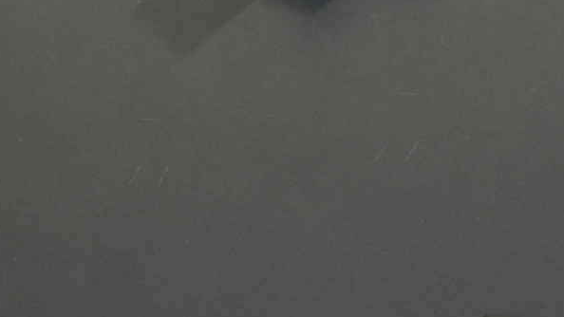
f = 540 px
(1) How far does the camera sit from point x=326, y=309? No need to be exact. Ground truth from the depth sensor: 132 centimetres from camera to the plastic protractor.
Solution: Somewhere near 43 centimetres.
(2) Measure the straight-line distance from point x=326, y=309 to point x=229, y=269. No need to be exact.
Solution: My estimate is 9 centimetres.
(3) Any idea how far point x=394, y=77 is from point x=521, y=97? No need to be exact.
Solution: They're about 9 centimetres apart.
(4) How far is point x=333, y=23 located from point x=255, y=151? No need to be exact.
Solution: About 10 centimetres, straight-line.
